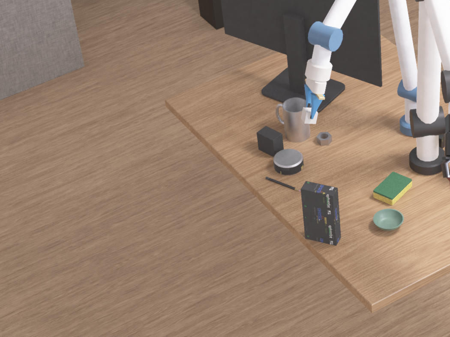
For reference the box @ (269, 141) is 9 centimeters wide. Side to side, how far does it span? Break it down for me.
Physical span ≈ 9.0 cm (your figure)
There's nothing to calculate: the width is 9.0 cm.
